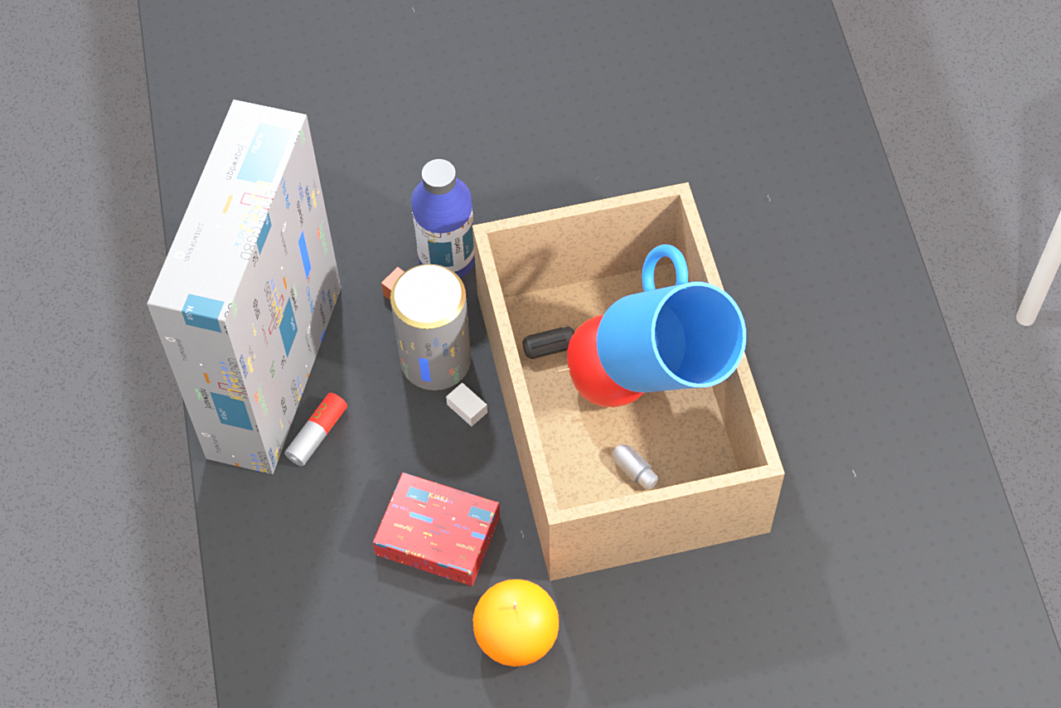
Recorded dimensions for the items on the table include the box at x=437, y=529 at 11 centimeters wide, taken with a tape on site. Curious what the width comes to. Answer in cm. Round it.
11 centimeters.

